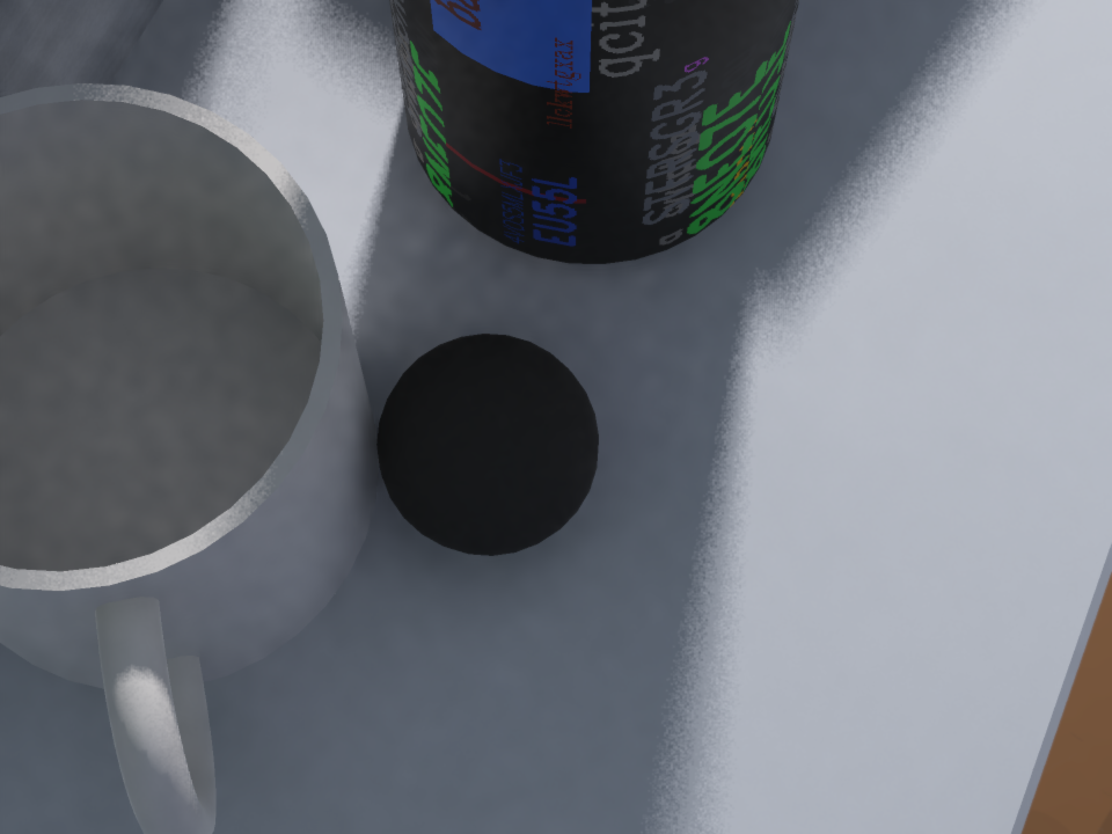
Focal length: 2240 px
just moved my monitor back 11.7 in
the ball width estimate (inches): 1.5
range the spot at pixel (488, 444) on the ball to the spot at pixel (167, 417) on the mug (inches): 2.9
